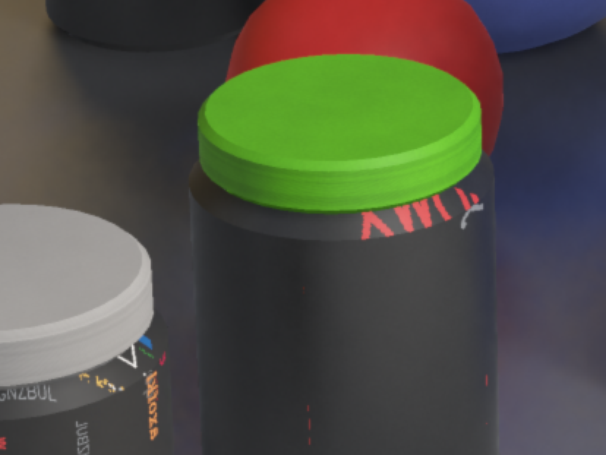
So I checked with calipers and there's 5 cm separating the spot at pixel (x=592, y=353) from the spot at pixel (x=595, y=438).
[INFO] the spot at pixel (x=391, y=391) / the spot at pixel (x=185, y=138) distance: 27 cm
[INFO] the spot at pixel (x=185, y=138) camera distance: 140 cm
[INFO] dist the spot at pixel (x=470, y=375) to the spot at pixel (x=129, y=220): 21 cm
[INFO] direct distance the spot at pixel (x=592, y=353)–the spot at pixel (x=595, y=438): 5 cm
